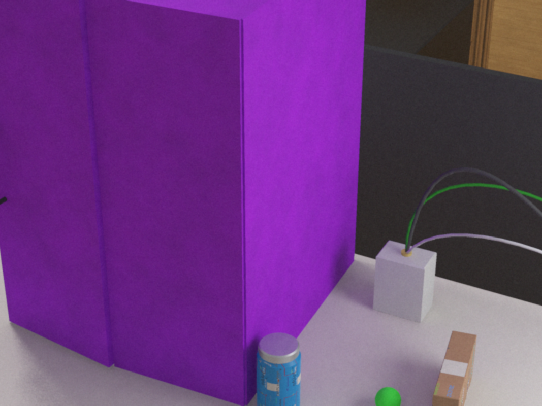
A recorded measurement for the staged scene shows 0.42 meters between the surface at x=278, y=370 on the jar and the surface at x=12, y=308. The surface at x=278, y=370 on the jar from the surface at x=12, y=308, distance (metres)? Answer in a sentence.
It's 0.42 meters.
